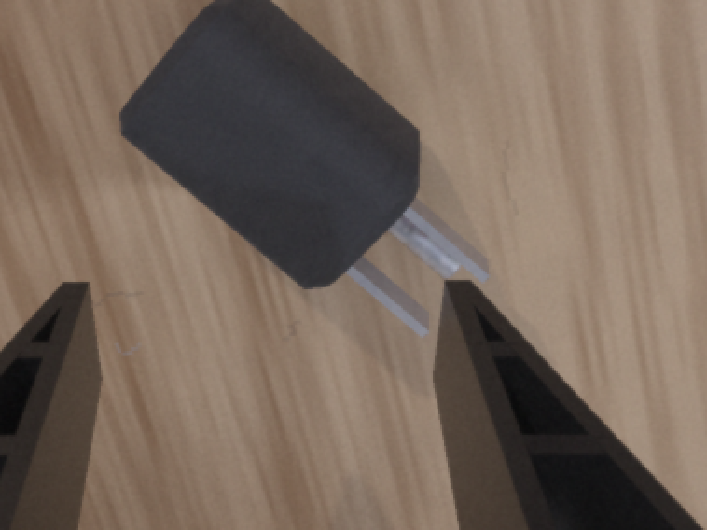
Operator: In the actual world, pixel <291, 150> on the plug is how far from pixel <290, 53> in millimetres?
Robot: Estimated: 14 mm.
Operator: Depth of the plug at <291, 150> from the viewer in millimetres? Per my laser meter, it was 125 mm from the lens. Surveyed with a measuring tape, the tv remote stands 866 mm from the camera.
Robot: 125 mm, as you mentioned.
